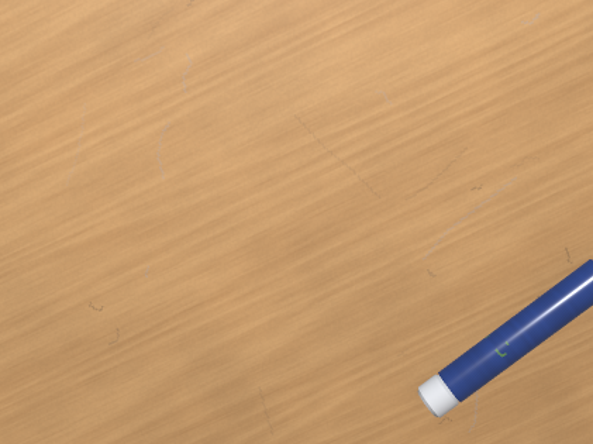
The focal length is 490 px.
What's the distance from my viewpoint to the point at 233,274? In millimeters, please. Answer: 147 mm
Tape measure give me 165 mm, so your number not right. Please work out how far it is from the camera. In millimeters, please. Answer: 165 mm
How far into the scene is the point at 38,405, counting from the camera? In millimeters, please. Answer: 173 mm
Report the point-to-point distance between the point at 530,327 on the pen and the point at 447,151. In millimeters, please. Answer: 63 mm
